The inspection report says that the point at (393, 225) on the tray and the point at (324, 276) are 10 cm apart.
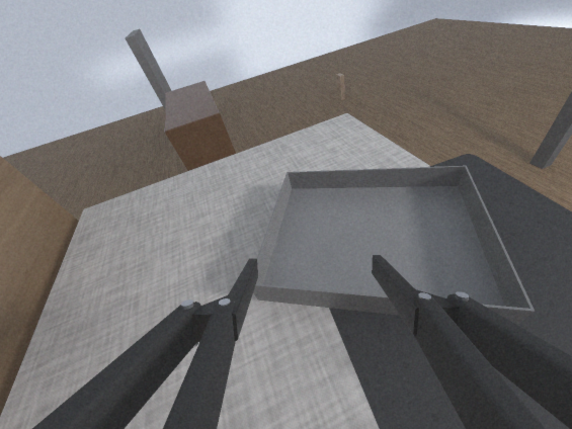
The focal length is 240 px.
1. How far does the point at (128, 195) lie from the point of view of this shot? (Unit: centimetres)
43.8 cm.
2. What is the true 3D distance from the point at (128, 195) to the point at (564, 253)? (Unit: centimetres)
I get 57.8 cm.
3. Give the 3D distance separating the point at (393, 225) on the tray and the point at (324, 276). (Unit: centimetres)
Based on your figure, 10 cm.
